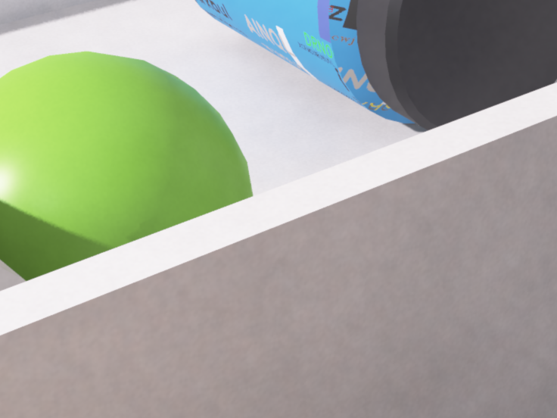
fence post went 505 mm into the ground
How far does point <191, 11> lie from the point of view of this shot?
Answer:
About 389 mm
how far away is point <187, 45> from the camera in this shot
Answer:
About 366 mm
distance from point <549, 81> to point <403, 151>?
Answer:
About 162 mm
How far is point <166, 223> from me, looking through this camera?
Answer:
About 200 mm
